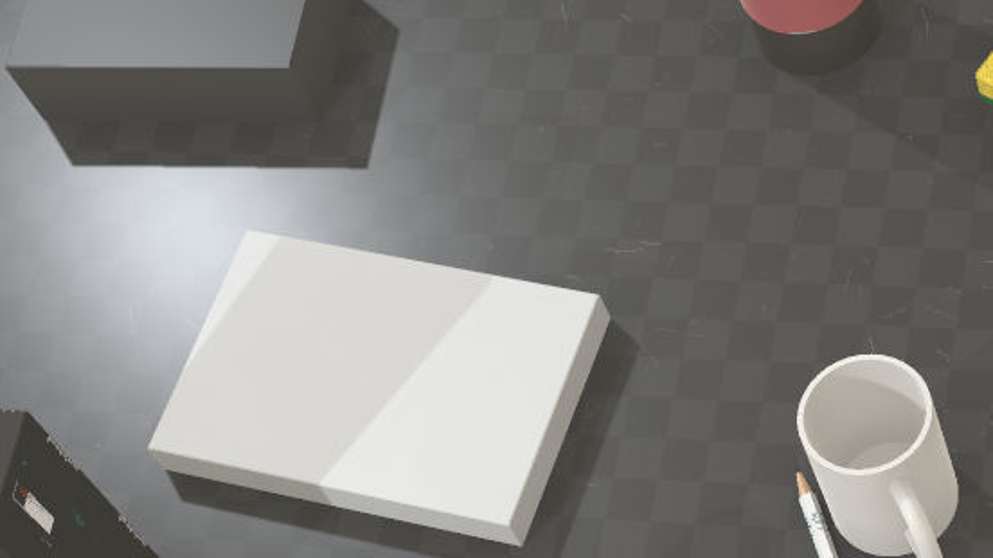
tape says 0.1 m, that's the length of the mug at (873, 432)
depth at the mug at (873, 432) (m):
1.36
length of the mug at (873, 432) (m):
0.1
